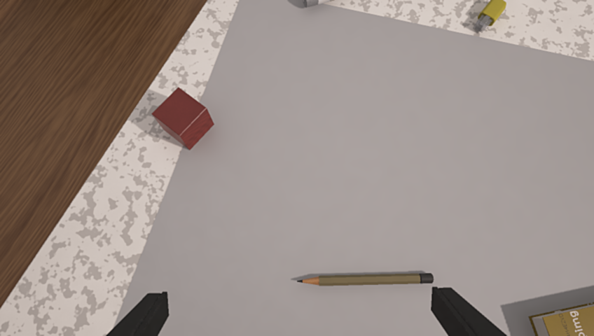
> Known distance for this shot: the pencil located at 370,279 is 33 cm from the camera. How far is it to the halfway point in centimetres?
16.5 cm
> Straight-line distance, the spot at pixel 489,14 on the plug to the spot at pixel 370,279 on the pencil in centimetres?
30.8 cm
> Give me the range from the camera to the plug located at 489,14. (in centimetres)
41.5 cm
